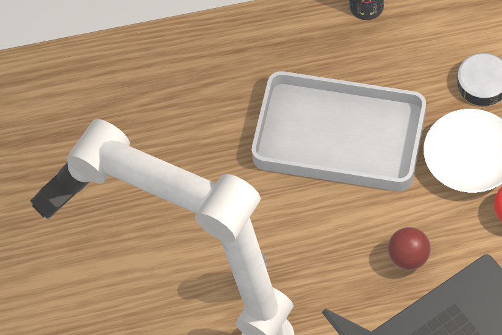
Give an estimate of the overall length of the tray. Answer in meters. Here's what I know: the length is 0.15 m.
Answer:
0.15 m
